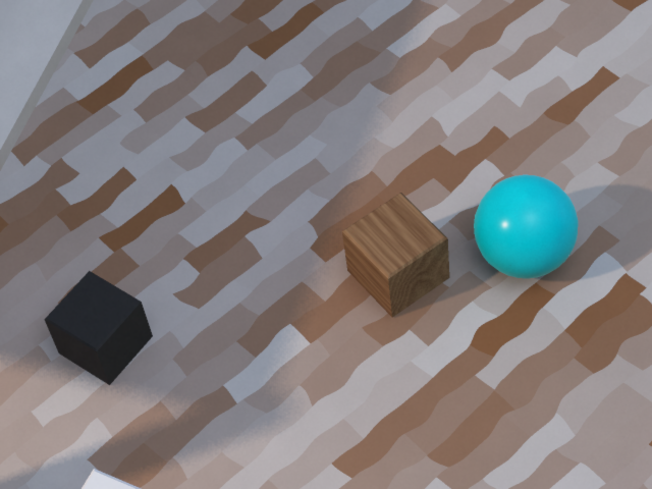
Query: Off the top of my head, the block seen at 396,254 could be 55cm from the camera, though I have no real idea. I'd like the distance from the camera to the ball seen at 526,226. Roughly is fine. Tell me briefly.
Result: The camera is 70cm from the ball seen at 526,226.
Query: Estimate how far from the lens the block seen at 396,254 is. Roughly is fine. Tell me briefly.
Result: 71cm or so.
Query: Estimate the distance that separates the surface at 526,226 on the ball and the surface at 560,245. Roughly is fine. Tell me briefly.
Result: It's about 2cm.
